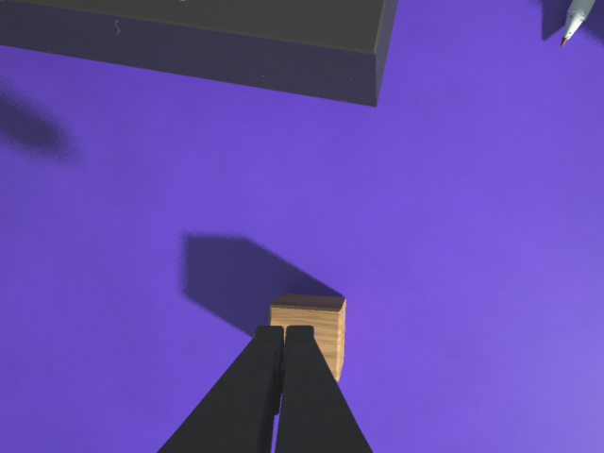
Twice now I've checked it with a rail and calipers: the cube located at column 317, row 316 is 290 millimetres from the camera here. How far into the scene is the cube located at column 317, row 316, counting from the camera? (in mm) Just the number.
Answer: 290
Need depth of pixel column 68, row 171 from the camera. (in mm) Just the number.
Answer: 362
